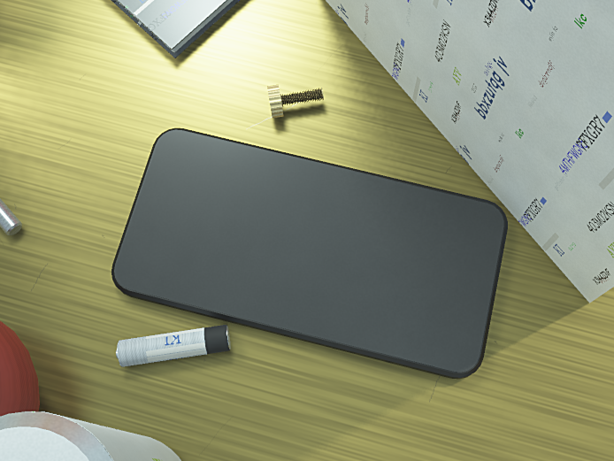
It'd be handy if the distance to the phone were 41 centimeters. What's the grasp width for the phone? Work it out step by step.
Depth ≈ 37.5 cm
Endpoints: (291, 337), (334, 164)
Span in the image = √((334 − 291)² + (337 − 164)²) = 178 px
Focal length ≈ 900 px
Physical span = depth × span in the image / focal length = 37.5 × 178 / 900 = 7.4 cm
